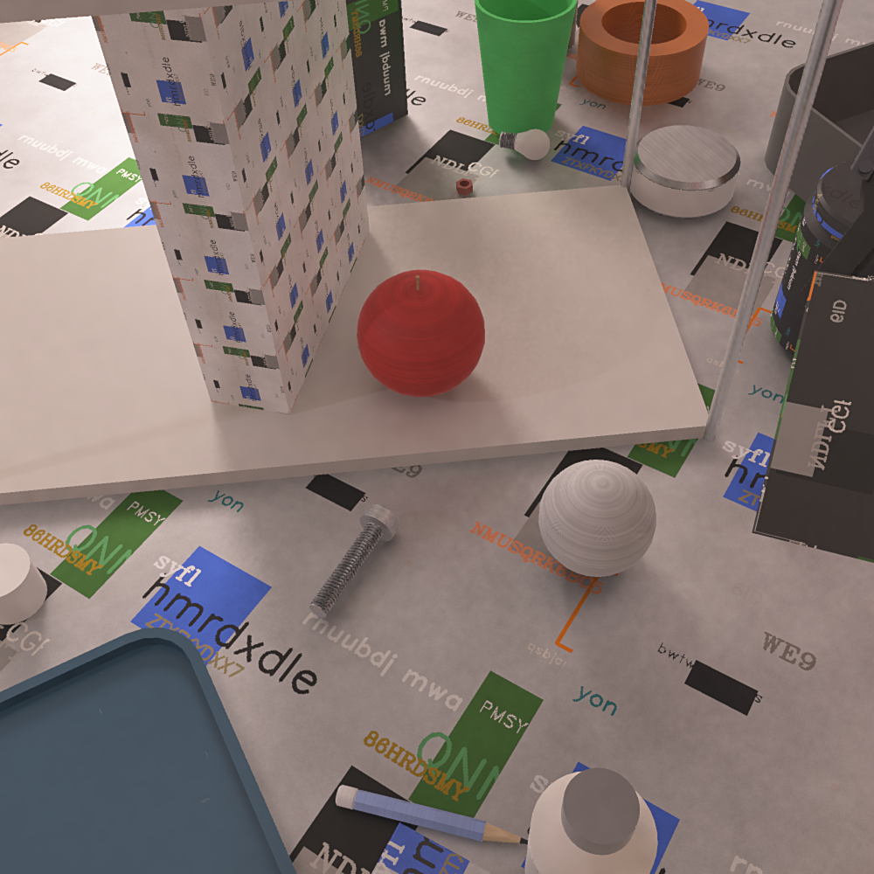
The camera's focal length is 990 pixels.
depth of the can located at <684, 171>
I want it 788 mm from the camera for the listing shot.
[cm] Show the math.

True size ~ 7.9 cm
Opposite edges: (634, 165), (736, 179)
Apparent size = sqrt((736 - 634)**2 + (179 - 165)**2) = 103 px
Distance = focal length * true size / apparent size = 990 * 7.9 / 103 = 75.9 cm
